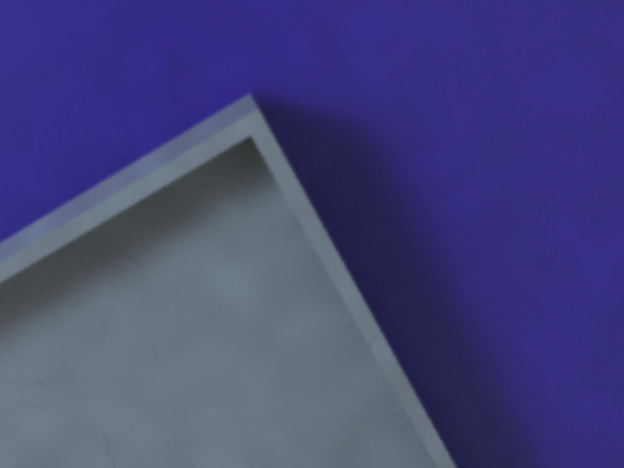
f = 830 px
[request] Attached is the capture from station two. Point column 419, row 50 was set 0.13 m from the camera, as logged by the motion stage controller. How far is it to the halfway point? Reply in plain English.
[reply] That comes to 0.065 m.
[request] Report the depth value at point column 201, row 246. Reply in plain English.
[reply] The distance between the lens and point column 201, row 246 is 0.13 m.
